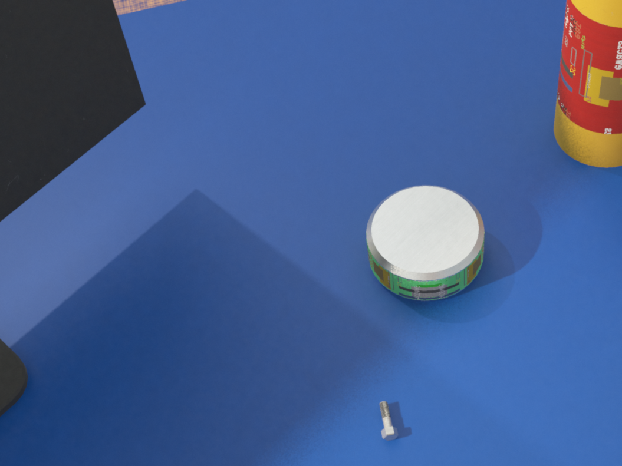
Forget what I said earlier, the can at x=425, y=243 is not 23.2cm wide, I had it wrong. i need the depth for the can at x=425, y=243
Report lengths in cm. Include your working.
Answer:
Real size ≈ 8.3 cm
Opposite edges: (367, 243), (483, 243)
Size in the image = 483 - 367 = 116 px
Focal length ≈ 1180 px
Depth = focal length × real size / size in the image = 1180 × 8.3 / 116 = 84.4 cm
